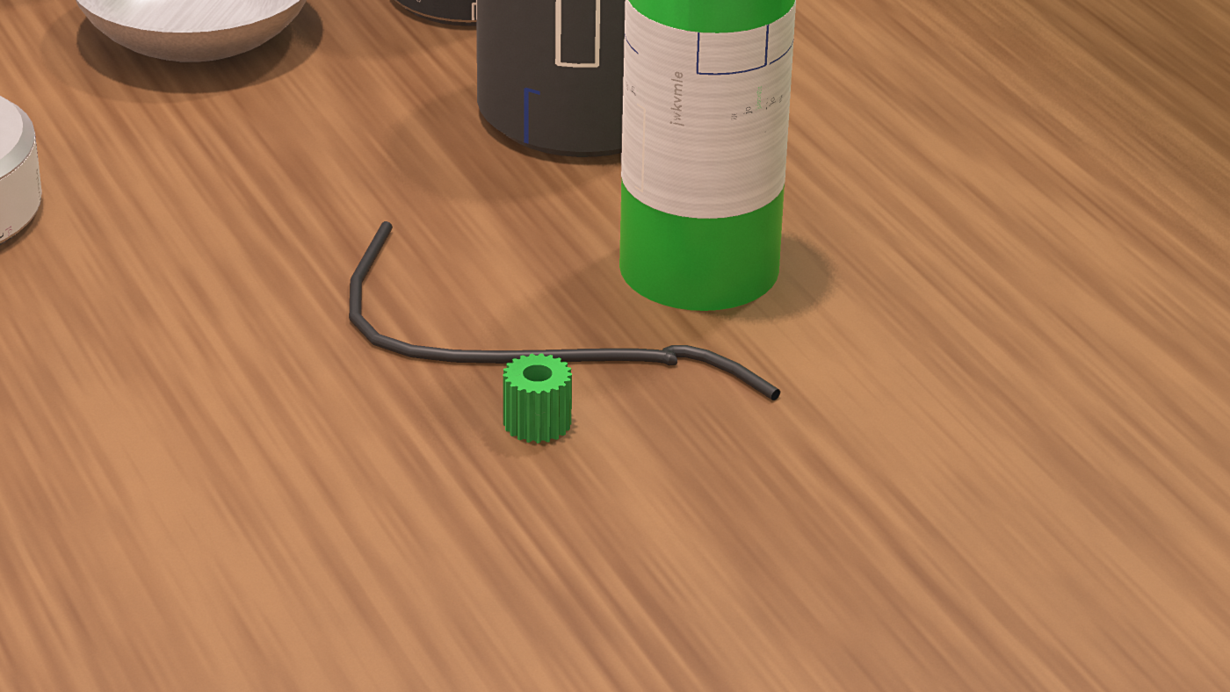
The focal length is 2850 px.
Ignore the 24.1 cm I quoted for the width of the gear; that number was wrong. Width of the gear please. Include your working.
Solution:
Distance ≈ 97.0 cm
Endpoints: (503, 398), (571, 398)
Apparent size = 571 - 503 = 68 px
Real size = distance × apparent size / focal length = 97.0 × 68 / 2850 = 2.3 cm
